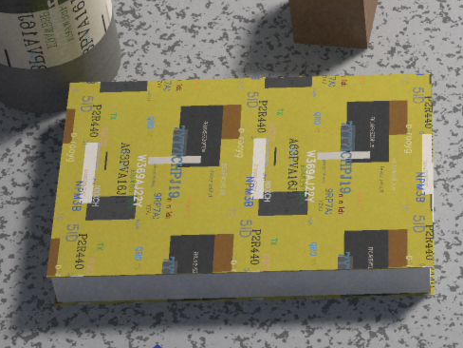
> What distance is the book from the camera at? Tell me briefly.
4.3ft, roughly.
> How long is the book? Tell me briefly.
Around 0.7ft long.
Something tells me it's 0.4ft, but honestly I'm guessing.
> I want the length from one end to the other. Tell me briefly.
Somewhere around 0.7ft.
